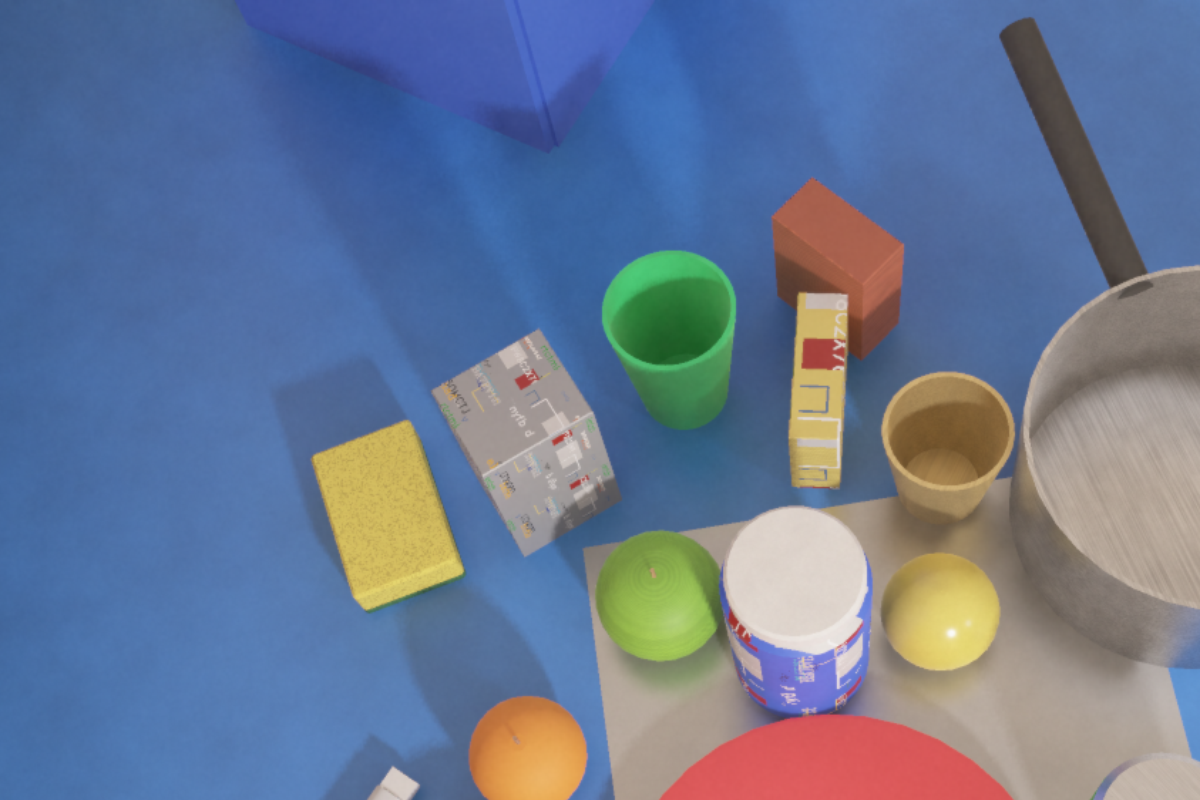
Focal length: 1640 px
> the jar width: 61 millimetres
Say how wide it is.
61 millimetres
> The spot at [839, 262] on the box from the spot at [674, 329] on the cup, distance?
I get 100 millimetres.
